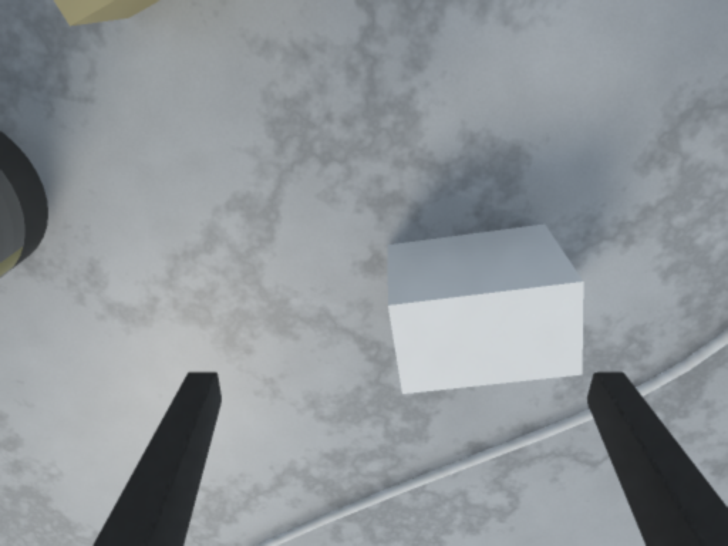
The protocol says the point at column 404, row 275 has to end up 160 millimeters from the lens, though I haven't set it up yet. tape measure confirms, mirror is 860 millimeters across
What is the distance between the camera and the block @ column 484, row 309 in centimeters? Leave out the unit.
16.5
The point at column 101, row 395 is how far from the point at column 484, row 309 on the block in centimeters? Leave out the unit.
16.7
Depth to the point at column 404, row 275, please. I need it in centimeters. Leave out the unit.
18.1
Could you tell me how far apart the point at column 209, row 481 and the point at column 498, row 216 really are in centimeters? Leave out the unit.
17.4
